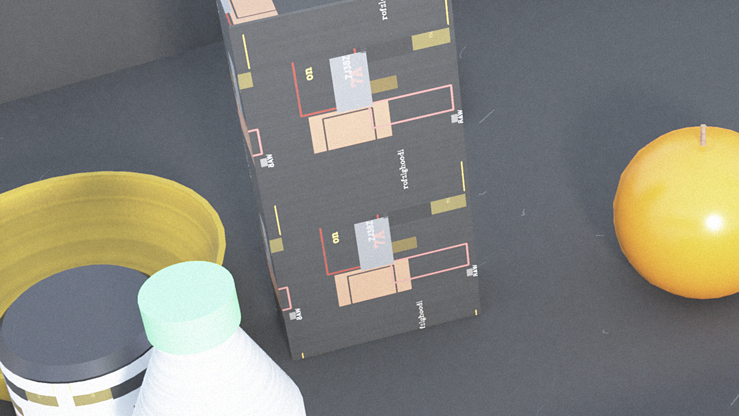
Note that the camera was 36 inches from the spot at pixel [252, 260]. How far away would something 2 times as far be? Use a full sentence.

That comes to 72 inches.

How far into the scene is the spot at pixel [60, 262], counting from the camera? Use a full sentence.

The range from the camera to the spot at pixel [60, 262] is 36 inches.

